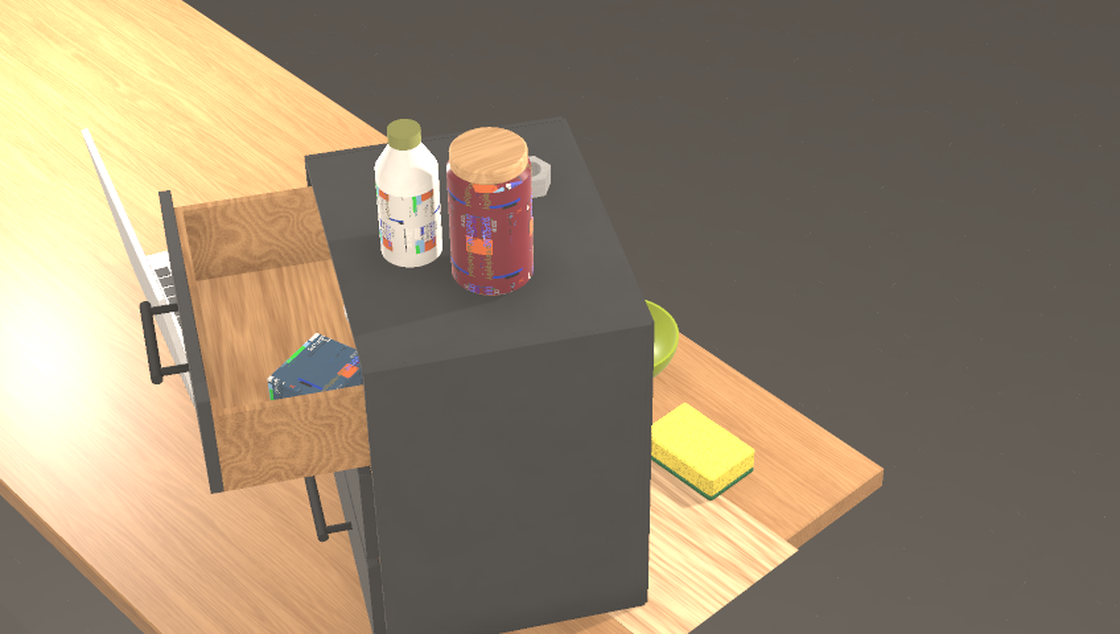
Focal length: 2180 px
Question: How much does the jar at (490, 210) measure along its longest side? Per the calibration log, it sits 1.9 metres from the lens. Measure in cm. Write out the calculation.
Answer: Distance ≈ 190.0 cm (from the question)
Edge pixels: (488, 127), (491, 295)
Apparent size = √((491 − 488)² + (295 − 127)²) = 168 px
Real size = distance × apparent size / focal length = 190.0 × 168 / 2180 = 14.6 cm
